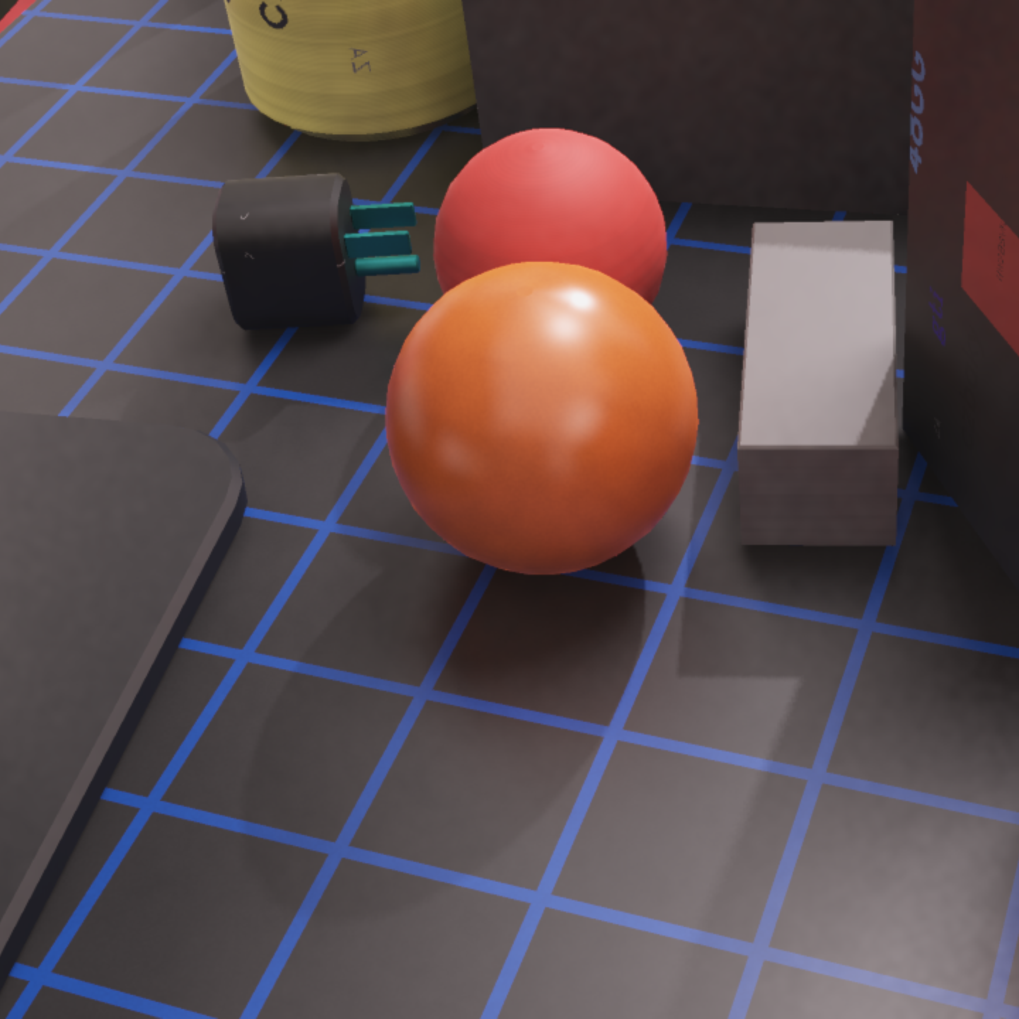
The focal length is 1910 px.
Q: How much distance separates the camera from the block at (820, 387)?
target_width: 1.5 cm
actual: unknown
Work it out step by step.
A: Actual span ≈ 3.3 cm
Edge pixels: (742, 383), (896, 383)
Span in the image = 896 − 742 = 154 px
Depth = focal length × actual span ÷ span in the image = 1910 × 3.3 ÷ 154 = 40.9 cm
